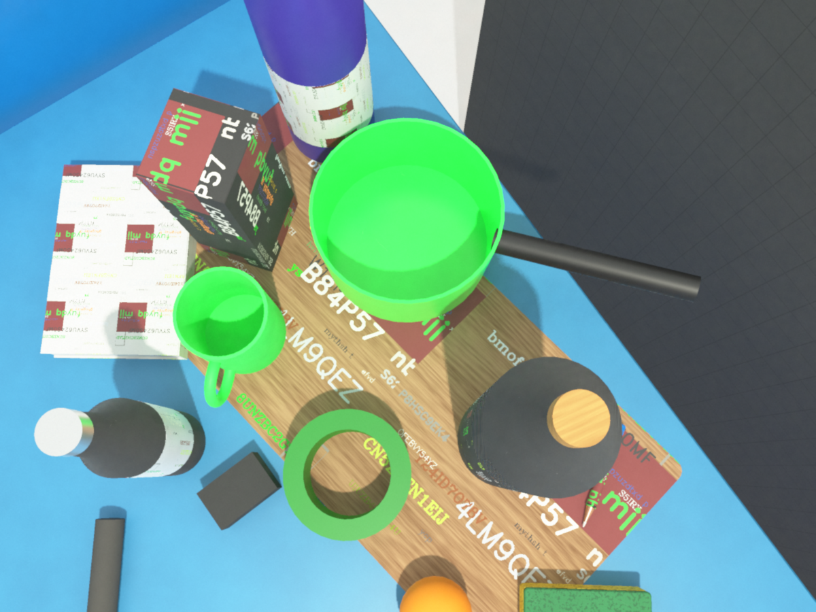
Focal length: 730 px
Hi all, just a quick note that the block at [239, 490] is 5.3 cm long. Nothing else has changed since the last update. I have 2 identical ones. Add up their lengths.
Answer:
Going by the figure you gave, it's 10.6 cm.
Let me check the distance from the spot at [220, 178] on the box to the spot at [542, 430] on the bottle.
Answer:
The Euclidean distance from the spot at [220, 178] on the box to the spot at [542, 430] on the bottle measures 24.6 cm.
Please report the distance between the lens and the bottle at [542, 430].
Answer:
The z-distance from the camera to the bottle at [542, 430] is 33.4 cm.
